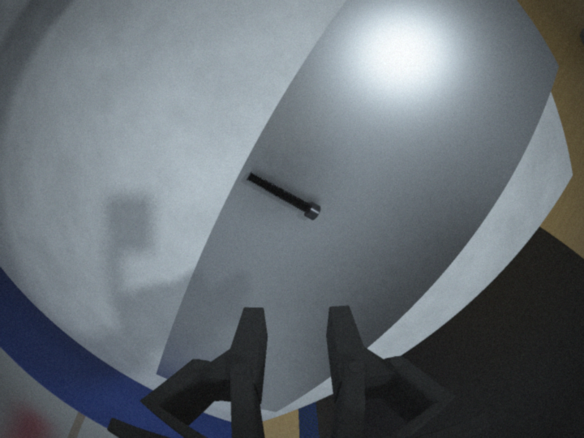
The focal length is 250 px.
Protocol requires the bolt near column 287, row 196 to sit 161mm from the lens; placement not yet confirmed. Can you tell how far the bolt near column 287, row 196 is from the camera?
174mm
